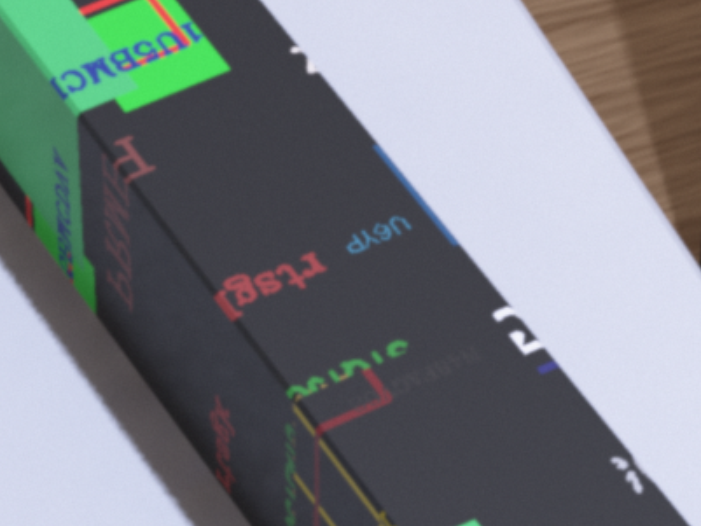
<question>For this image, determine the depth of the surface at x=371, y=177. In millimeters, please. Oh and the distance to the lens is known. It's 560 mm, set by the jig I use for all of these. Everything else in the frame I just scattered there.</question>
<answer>560 mm</answer>
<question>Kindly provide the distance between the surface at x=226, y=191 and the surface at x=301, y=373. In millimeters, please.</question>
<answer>~31 mm</answer>
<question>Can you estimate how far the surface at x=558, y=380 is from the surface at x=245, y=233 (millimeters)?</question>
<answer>~44 mm</answer>
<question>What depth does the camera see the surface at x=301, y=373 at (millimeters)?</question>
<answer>~539 mm</answer>
